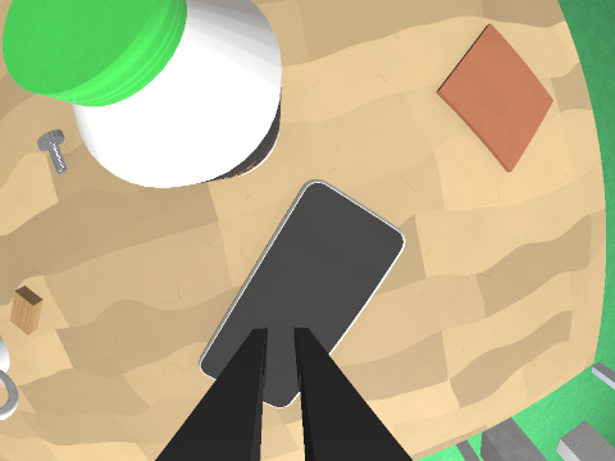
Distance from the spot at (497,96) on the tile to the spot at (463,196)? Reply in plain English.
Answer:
Estimated: 2.9 in.
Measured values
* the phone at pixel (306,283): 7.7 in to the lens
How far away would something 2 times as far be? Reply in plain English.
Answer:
Going by the figure you gave, it's 15.4 in.
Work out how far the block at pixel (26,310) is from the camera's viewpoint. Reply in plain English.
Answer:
Depth: 7 in.
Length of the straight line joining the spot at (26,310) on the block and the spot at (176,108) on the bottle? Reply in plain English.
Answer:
Straight line: 9.2 in.
